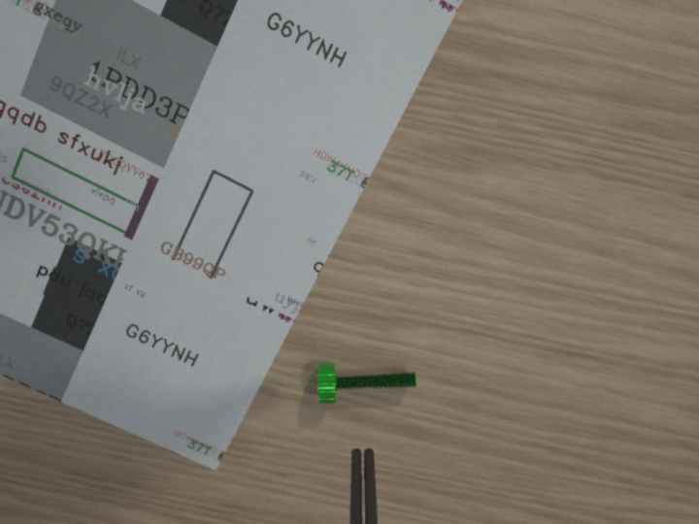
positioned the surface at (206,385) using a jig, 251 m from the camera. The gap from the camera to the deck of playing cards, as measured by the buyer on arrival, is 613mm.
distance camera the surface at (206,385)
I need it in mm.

Roughly 251mm. The 251 m figure must have the wrong number or unit.

